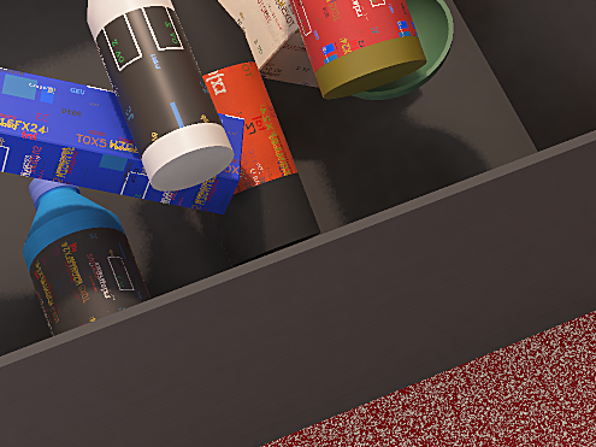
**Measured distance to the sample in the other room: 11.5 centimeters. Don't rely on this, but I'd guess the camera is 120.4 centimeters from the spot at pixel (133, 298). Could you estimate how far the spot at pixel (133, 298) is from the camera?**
101.4 centimeters.

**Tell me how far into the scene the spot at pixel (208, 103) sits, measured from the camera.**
94.1 centimeters.

